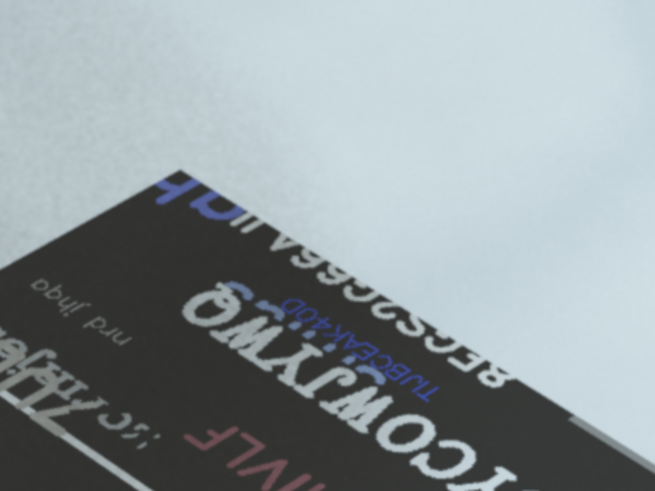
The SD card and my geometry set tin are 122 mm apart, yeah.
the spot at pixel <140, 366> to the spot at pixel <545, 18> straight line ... 143 mm
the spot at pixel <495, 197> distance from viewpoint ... 612 mm
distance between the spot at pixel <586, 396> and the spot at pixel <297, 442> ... 69 mm
